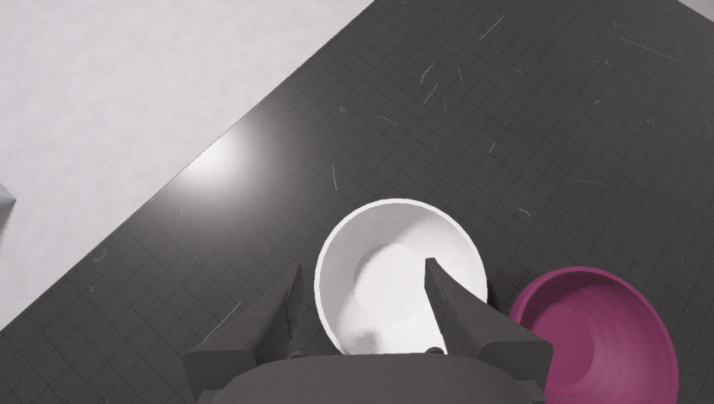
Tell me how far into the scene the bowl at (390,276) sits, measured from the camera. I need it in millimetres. 215 millimeters
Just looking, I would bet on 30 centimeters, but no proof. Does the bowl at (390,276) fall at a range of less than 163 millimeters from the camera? no
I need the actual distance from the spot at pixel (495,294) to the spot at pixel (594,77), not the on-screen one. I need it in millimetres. 239 millimeters
